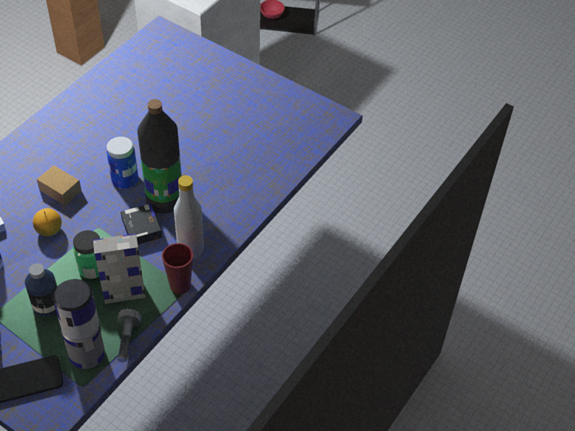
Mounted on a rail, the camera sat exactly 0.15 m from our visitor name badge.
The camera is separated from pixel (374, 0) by 4.08 m.
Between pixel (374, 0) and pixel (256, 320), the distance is 1.73 m.
